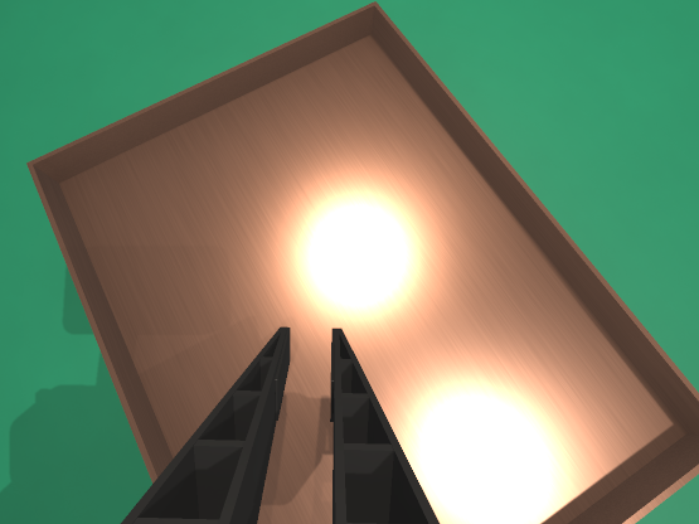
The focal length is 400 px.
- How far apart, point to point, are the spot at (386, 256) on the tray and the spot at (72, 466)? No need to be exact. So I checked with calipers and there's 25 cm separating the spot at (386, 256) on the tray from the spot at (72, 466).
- 25 cm
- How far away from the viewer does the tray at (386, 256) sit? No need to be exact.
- 30 cm
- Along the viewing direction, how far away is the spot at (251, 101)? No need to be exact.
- 33 cm
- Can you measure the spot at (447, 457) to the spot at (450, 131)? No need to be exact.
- 24 cm
